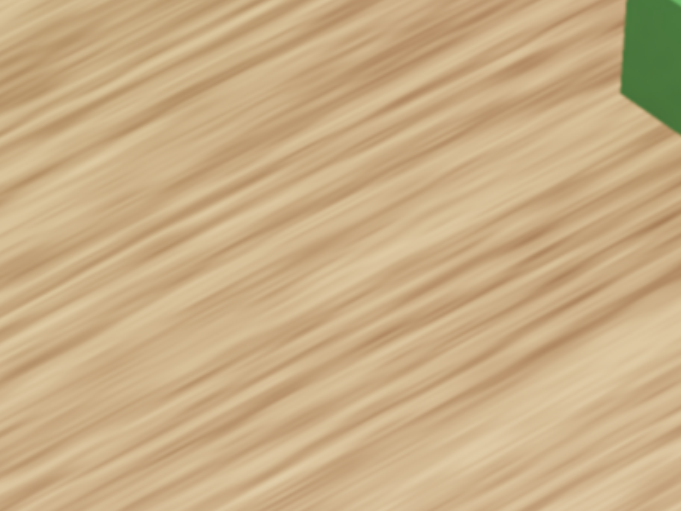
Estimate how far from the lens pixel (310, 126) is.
about 6.9 feet
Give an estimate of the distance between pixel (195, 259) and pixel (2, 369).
about 0.3 feet
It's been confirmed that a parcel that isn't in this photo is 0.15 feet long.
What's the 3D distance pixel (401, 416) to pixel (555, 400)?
about 0.2 feet
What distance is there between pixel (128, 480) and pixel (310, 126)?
about 0.6 feet
